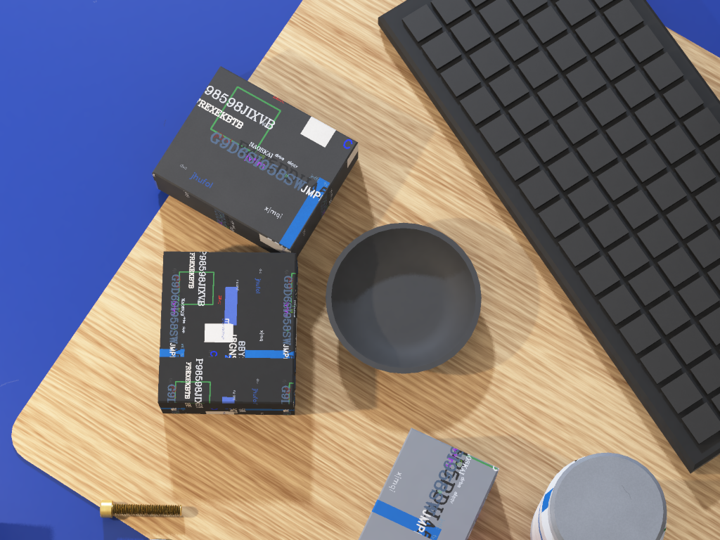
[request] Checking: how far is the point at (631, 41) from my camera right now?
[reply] 116.3 cm
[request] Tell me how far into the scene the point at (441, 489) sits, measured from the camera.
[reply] 108.1 cm
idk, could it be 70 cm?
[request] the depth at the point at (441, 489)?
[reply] 108.1 cm
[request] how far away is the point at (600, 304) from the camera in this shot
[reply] 112.8 cm
